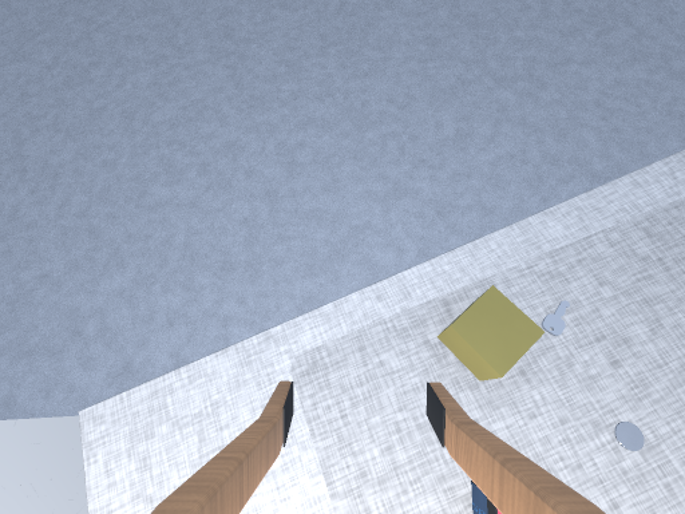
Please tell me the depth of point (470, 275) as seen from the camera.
About 364mm.
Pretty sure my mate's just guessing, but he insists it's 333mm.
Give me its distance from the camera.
About 364mm.
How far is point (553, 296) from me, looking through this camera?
About 350mm.
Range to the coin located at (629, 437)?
About 296mm.
